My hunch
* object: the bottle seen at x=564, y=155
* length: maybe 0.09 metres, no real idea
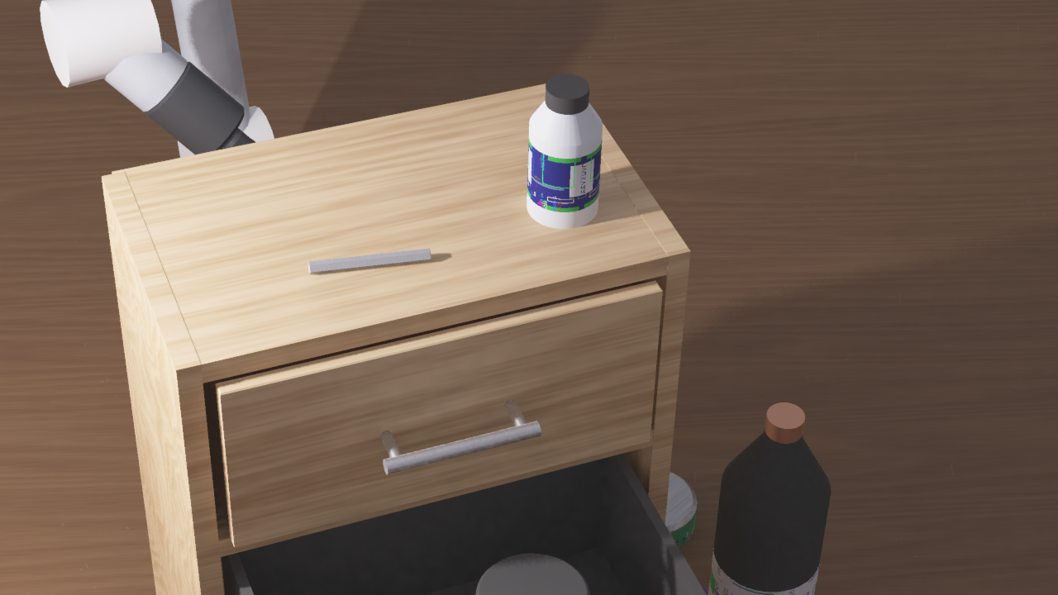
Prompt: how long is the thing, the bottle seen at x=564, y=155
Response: 0.11 metres

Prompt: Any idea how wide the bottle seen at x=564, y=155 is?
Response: 0.05 metres

